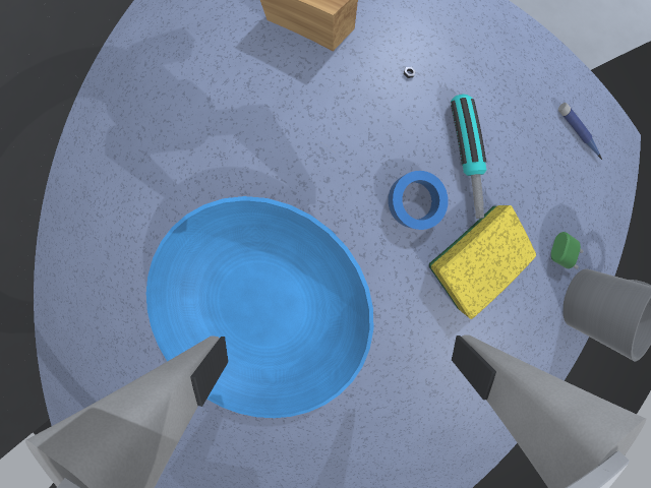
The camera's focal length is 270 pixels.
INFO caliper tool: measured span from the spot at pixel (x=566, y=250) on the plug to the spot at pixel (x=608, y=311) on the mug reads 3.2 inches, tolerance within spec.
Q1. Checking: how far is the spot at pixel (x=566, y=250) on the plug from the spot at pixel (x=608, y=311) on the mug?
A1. 3.2 inches

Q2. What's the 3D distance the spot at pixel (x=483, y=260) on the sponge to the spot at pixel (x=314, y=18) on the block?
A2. 9.5 inches

